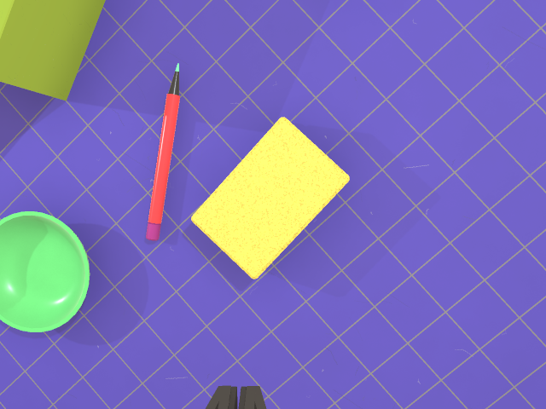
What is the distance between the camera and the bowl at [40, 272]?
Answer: About 14.3 inches
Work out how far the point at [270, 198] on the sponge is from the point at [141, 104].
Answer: About 4.9 inches
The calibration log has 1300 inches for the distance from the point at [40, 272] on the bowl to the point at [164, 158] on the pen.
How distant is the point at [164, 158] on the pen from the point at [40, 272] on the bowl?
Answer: That 1300 inches doesn't fit this picture. I'd estimate 5.2 inches.
